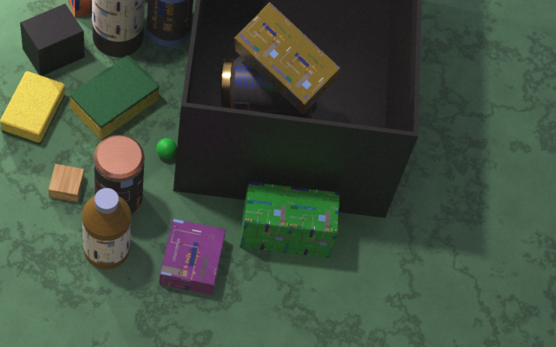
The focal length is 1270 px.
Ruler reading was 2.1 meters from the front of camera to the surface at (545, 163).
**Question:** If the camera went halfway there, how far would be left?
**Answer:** 1.05 meters.

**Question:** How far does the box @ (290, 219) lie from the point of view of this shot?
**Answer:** 1.89 meters.

